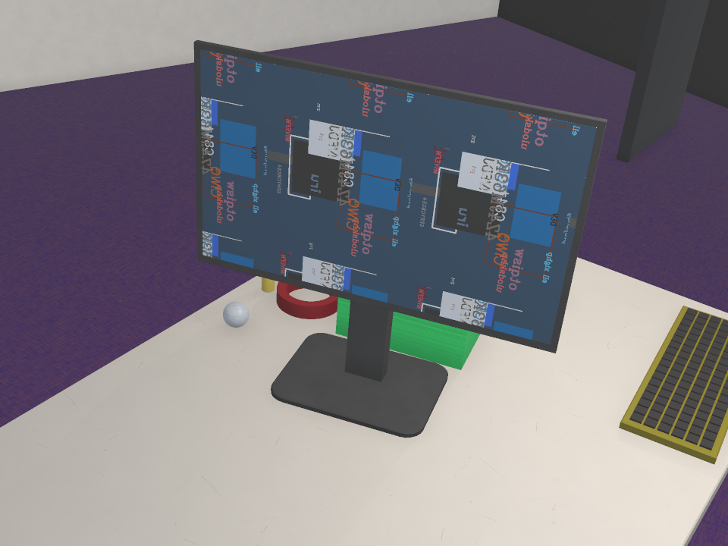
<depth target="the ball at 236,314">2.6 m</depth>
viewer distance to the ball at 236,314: 2.6 m
